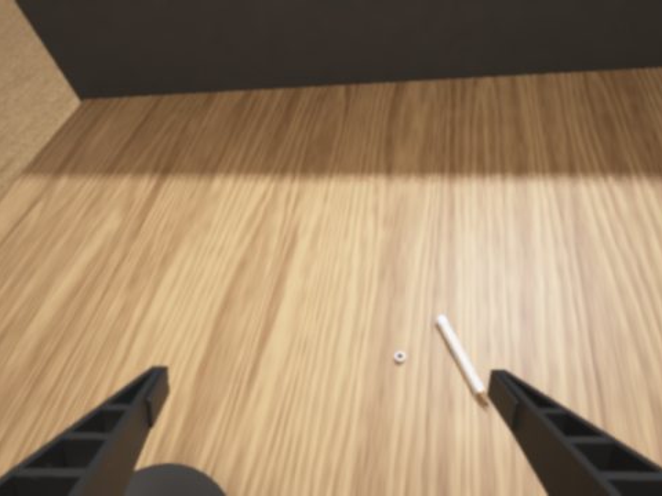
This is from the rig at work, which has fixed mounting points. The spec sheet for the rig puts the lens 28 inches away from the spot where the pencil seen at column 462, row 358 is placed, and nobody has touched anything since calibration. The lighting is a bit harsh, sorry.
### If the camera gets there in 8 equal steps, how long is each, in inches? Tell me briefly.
That would be 3.5 inches.

